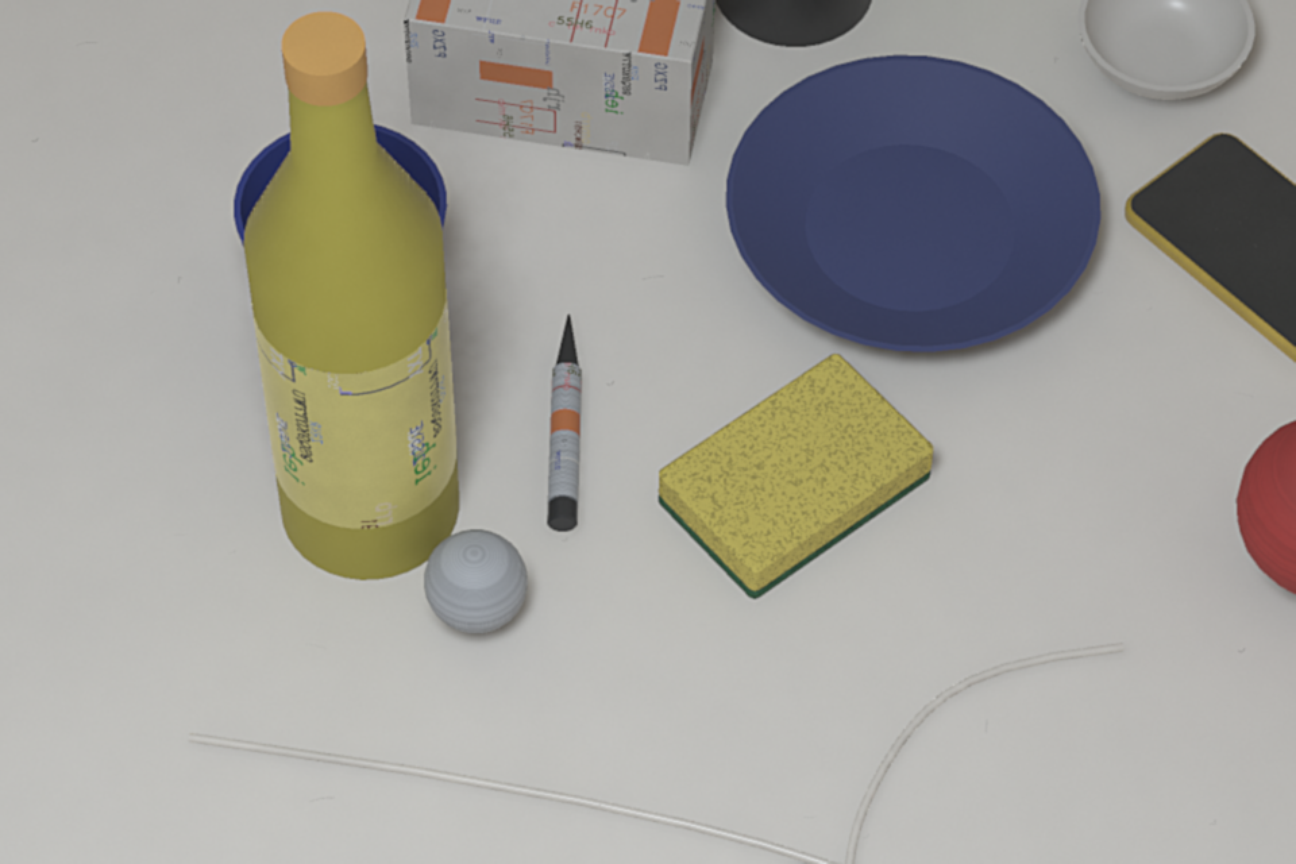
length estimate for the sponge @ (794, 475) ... 0.3 ft
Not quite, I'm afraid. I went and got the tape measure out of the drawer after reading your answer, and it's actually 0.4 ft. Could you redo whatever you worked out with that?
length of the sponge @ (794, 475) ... 0.4 ft
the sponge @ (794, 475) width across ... 0.3 ft
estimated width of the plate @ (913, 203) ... 0.6 ft
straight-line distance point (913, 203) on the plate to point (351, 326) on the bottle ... 1.4 ft
